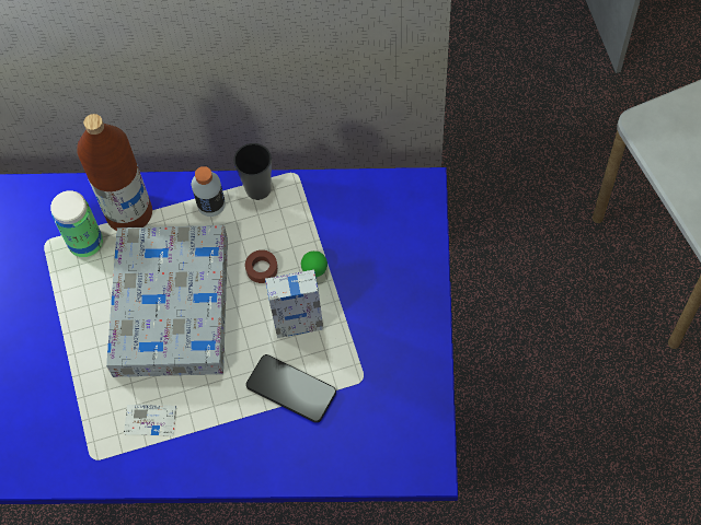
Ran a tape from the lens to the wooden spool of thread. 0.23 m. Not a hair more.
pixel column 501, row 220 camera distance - 3.29 m
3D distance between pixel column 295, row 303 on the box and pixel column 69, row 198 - 0.44 m
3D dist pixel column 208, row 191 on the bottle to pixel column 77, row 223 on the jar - 0.24 m
